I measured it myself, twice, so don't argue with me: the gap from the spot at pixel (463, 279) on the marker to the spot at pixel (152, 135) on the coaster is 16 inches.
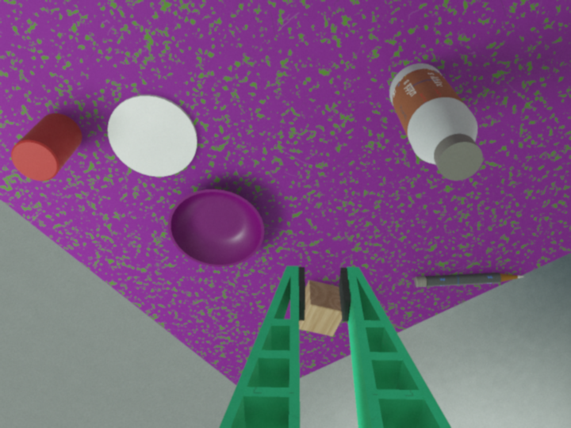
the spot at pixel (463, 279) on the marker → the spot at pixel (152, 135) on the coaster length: 16 inches.
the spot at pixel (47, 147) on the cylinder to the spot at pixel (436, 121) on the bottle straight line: 13.5 inches.
